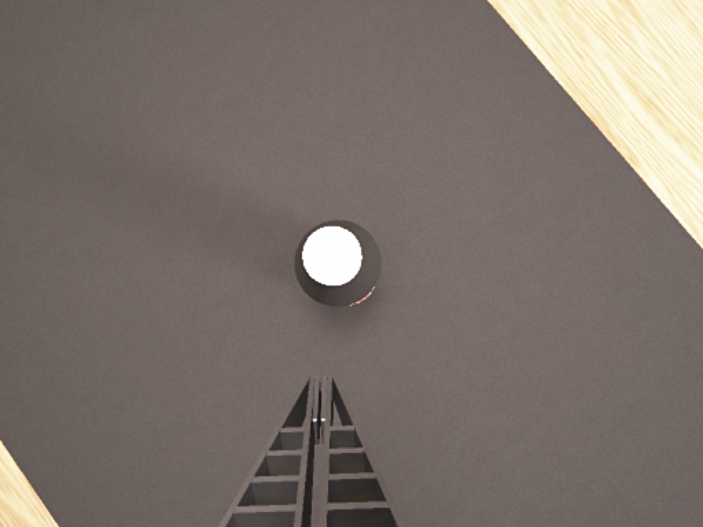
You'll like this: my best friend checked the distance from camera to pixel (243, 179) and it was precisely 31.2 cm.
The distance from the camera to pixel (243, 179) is 31.2 cm.
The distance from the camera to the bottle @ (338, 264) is 18.4 cm.
